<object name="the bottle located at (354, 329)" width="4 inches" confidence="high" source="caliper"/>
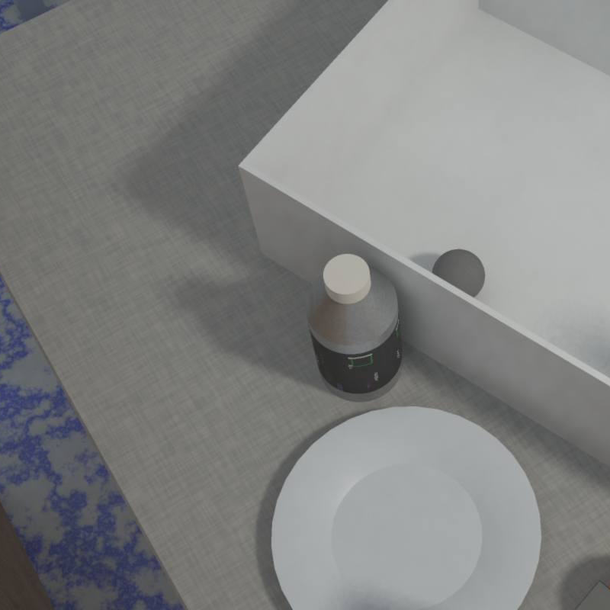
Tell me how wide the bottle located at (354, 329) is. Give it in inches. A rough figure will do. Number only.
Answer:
4
